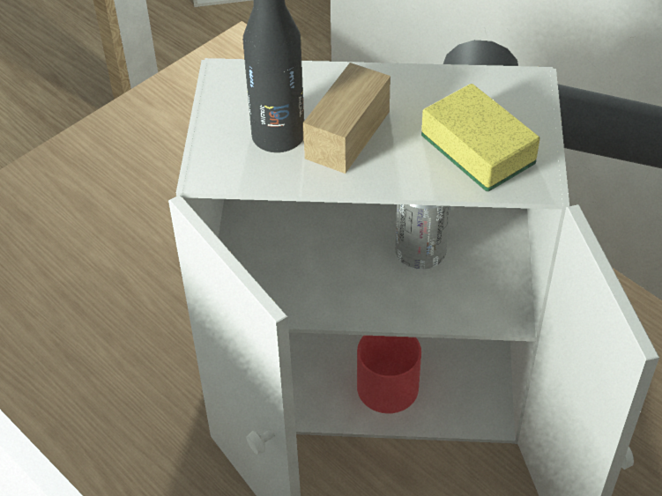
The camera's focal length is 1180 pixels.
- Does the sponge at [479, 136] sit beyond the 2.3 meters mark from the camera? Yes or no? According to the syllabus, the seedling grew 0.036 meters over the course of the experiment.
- no
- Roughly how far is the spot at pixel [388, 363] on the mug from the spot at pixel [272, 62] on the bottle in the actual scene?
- 0.6 meters
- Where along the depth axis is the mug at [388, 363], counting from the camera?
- 1.7 meters
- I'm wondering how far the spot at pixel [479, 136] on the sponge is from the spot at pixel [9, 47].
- 2.3 meters
